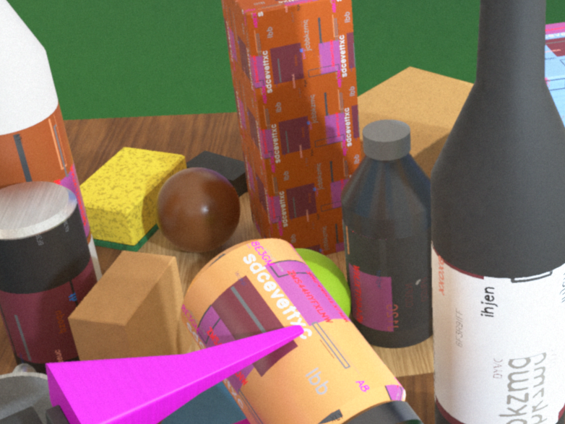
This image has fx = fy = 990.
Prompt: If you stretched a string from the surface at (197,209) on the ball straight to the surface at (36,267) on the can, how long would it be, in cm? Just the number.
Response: 15.8

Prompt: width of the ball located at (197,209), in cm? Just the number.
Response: 6.5

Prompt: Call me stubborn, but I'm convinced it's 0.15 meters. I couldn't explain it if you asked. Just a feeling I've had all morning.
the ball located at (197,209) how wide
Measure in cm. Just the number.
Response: 6.5

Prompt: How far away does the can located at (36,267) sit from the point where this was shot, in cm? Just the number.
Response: 61.2

